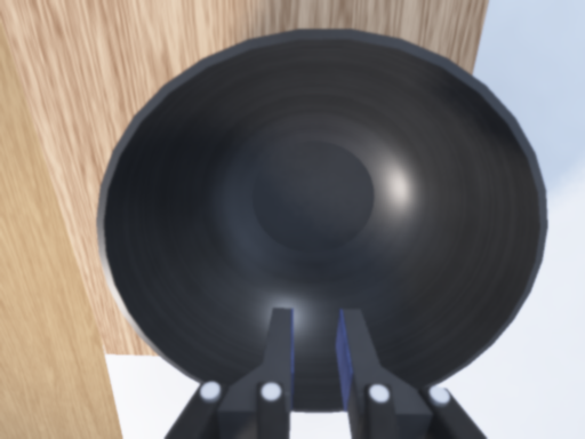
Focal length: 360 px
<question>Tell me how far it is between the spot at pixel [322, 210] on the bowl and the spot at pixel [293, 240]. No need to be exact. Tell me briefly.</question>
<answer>Close to 3 centimetres.</answer>
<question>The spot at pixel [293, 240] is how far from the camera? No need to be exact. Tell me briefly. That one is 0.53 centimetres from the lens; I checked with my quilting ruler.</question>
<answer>I think there's been a mix-up: it looks like 24 centimetres, not 0.53 centimetres.</answer>
